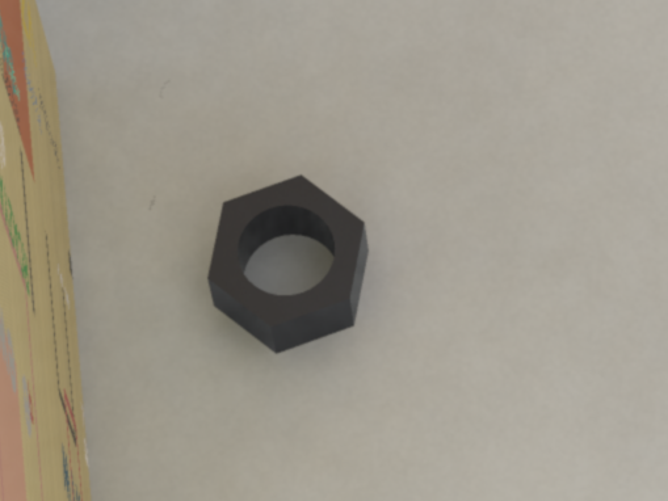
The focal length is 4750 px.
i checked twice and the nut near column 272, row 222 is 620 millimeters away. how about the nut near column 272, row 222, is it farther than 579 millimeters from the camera Yes.
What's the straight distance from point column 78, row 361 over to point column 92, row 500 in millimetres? 18
